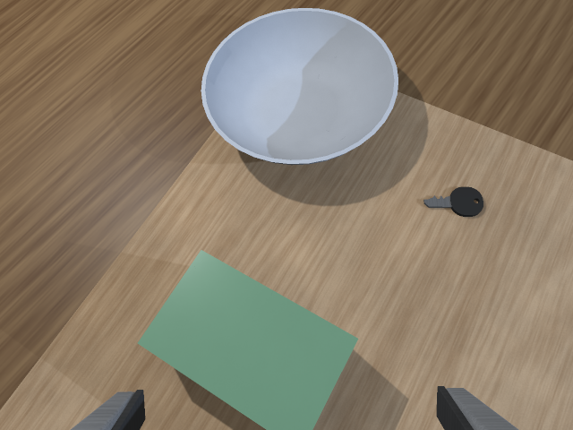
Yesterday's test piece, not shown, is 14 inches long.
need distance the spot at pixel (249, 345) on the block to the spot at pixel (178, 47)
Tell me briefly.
Looks like 11 inches.
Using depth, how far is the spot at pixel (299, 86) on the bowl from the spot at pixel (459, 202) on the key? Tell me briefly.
roughly 6 inches
